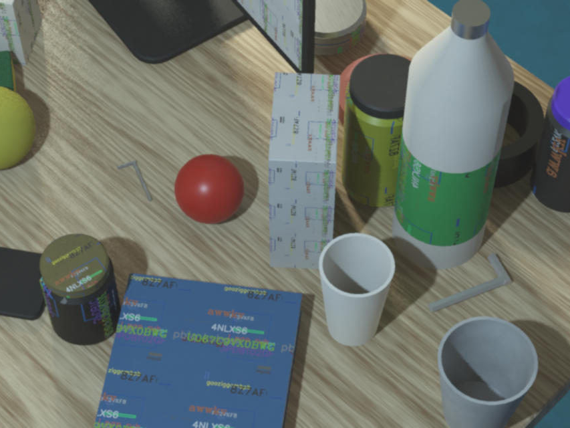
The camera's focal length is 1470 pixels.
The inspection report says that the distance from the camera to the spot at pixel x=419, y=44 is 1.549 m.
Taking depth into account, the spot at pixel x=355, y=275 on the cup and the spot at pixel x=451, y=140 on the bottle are 0.175 m apart.
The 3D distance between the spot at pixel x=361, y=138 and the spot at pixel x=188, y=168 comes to 0.167 m.
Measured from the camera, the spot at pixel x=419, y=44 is 1.549 m away.
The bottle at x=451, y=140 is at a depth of 1.227 m.
